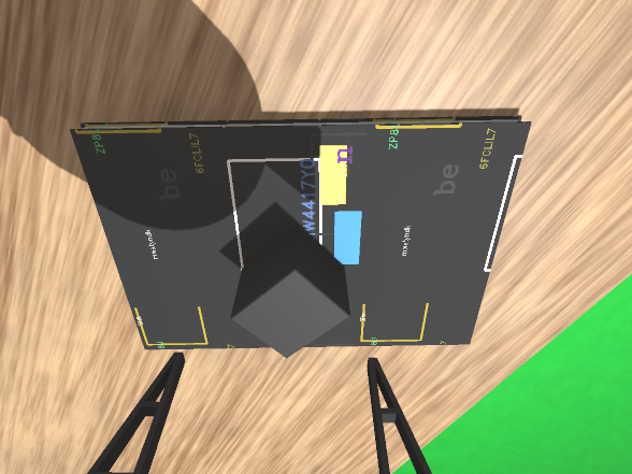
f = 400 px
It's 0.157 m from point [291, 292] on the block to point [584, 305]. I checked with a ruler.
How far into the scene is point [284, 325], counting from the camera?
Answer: ~0.152 m
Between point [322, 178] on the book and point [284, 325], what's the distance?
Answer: ~0.058 m
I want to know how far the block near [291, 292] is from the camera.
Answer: ~0.144 m
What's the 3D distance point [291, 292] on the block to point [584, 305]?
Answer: 0.157 m
